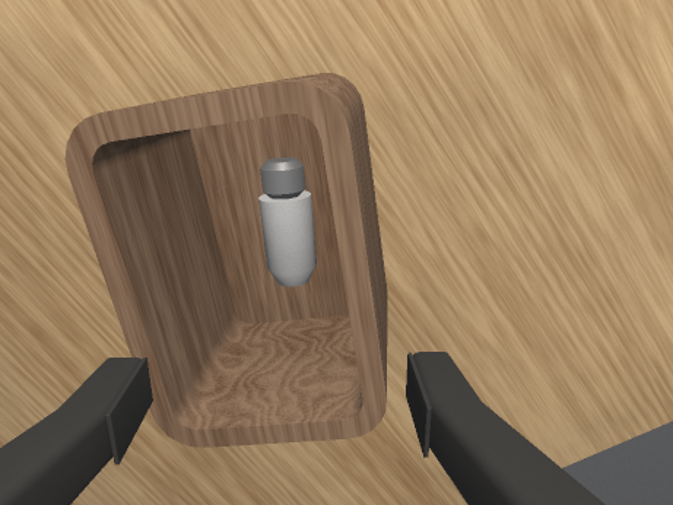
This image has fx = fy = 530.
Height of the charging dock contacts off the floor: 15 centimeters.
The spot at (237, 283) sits 24 centimeters from the camera.
